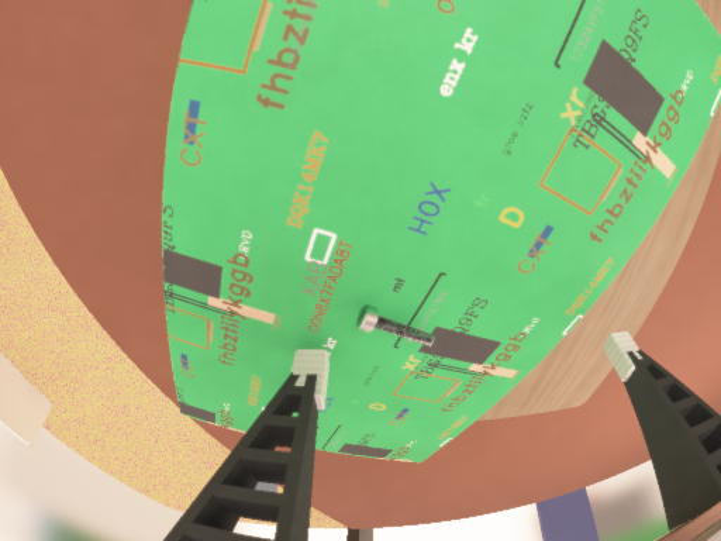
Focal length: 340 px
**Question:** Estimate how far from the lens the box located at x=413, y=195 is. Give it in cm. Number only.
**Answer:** 7.7

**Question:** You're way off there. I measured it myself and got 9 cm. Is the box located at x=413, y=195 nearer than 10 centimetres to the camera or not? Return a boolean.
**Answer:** true

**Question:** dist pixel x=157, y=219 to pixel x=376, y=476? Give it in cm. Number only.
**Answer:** 48.4

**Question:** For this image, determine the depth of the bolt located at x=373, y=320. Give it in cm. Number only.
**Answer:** 10.8

